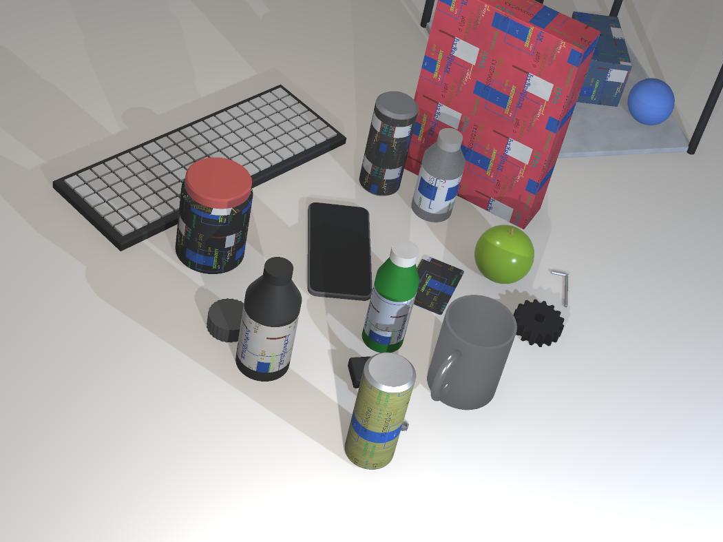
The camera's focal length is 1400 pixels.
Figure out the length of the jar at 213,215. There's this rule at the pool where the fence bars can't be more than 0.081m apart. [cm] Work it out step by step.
Distance from the camera ≈ 159.7 cm
Endpoints: (208, 273), (220, 158)
Size in pixels = √((220 − 208)² + (273 − 158)²) = 116 px
True size = distance from the camera × size in pixels / focal length = 159.7 × 116 / 1400 = 13.2 cm
